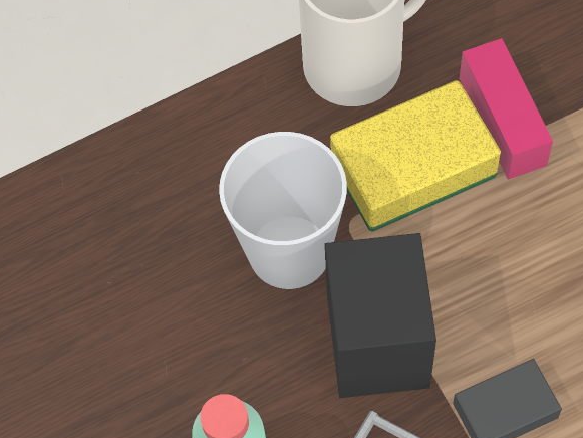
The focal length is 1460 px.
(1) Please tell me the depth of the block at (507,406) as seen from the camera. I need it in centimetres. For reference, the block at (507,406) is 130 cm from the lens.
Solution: 130
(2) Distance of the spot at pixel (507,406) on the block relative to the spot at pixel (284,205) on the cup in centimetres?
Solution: 28.7
